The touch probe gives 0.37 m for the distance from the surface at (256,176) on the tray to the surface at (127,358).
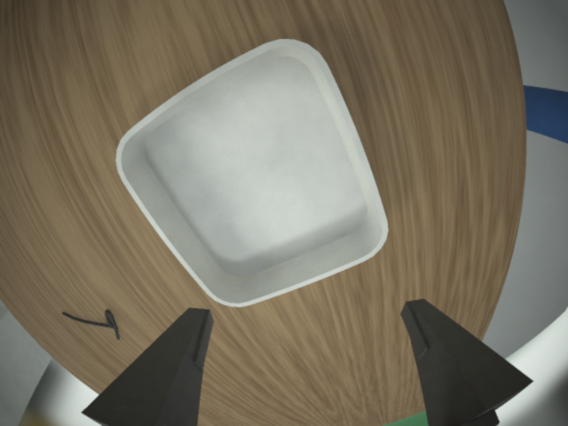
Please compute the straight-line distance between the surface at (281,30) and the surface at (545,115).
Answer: Straight line: 0.427 m.
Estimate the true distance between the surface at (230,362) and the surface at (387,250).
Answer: 0.244 m
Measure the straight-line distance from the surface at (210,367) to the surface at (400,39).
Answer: It comes to 0.419 m.
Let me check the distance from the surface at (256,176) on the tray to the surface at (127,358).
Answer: 0.37 m
